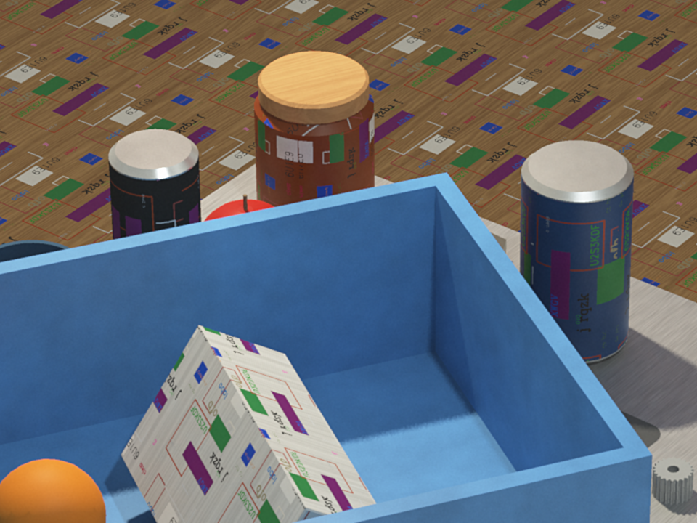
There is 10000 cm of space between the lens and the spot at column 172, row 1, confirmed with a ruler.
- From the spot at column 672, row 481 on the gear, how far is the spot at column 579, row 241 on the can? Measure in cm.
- 16 cm.
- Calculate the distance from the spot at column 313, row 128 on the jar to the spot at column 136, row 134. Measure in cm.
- 15 cm.
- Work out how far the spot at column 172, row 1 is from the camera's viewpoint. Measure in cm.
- About 450 cm, going by the photo. Is 10000 cm a typo?
